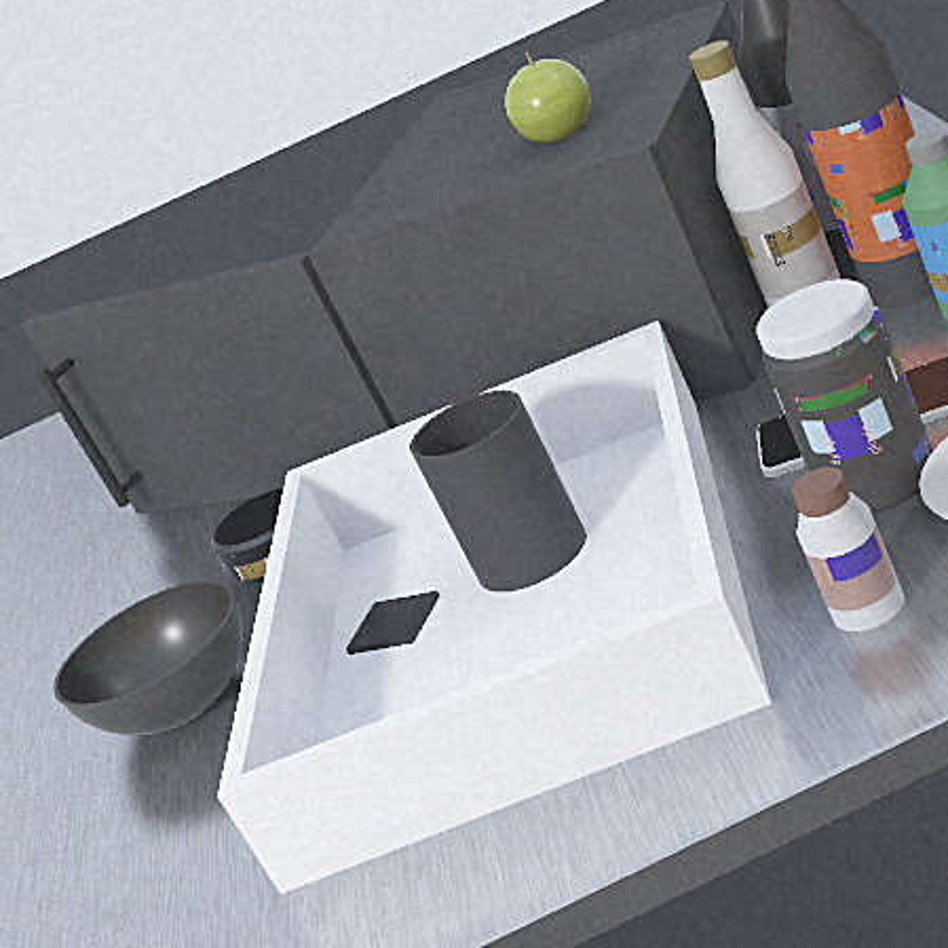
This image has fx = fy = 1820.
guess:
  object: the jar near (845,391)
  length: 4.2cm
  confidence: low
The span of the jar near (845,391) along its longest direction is 14.5cm.
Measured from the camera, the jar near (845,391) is 109.5cm away.
